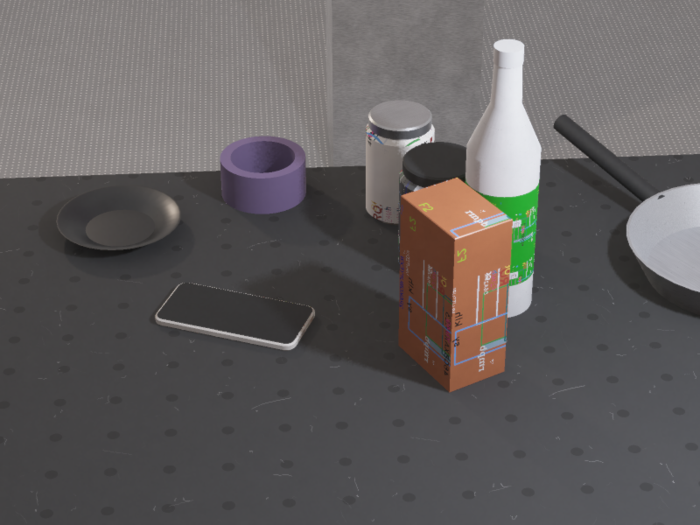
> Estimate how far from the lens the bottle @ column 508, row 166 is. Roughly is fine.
Approximately 176 cm
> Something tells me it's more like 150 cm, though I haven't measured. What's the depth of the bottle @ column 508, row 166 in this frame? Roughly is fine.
Approximately 176 cm
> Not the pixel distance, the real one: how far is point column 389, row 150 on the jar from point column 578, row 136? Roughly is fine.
Approximately 25 cm
